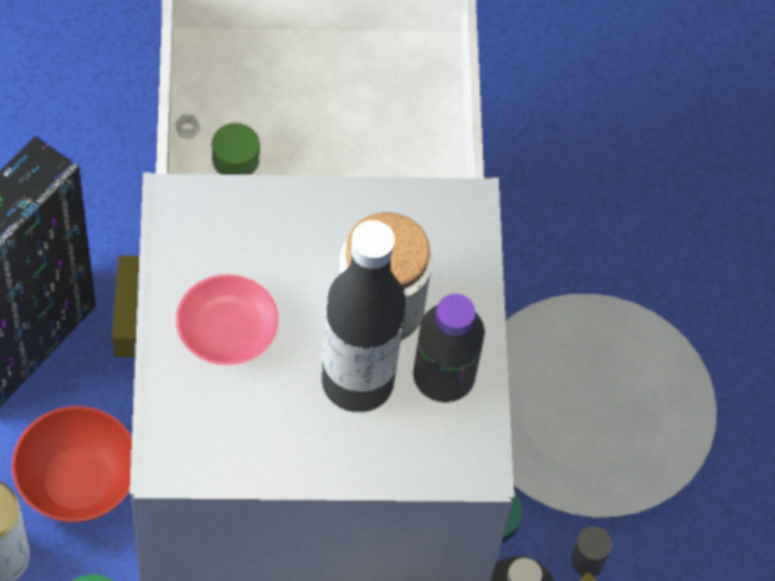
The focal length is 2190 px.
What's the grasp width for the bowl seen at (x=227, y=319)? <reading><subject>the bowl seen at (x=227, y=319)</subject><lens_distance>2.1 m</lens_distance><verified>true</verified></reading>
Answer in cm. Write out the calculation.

Distance = 210.0 cm (your figure)
Opposite edges: (193, 353), (260, 285)
Size in pixels = √((260 − 193)² + (353 − 285)²) = 95 px
Actual size = distance × size in pixels ÷ focal length = 210.0 × 95 ÷ 2190 = 9.1 cm
